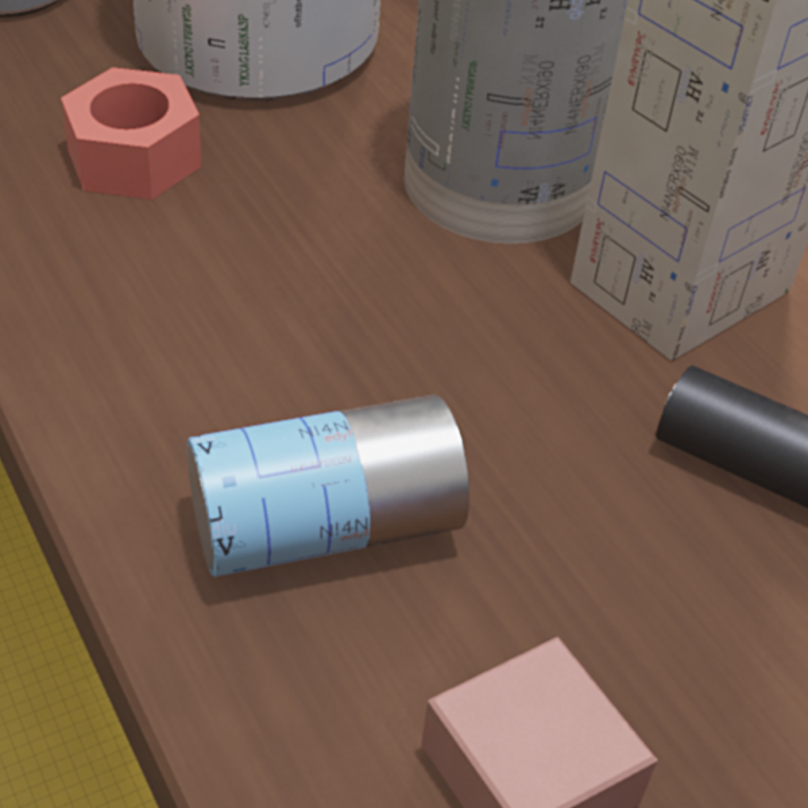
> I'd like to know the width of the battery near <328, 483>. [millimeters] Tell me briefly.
Looks like 32 mm.
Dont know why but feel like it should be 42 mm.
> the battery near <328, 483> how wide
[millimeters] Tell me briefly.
About 32 mm across.
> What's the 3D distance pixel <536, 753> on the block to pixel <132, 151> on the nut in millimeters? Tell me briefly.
roughly 223 mm
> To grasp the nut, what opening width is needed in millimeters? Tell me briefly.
Close to 41 mm.
